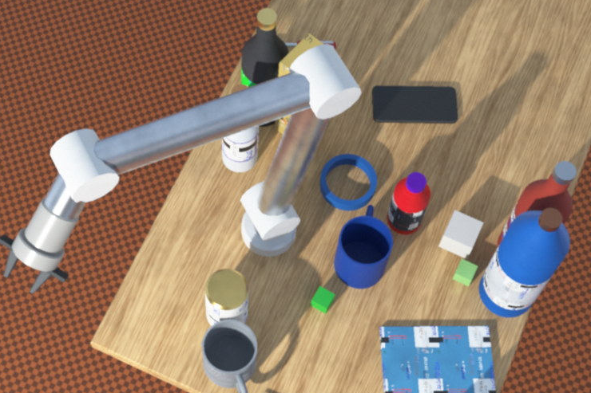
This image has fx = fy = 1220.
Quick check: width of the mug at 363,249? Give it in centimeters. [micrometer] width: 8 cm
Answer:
8
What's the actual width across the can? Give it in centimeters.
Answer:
6
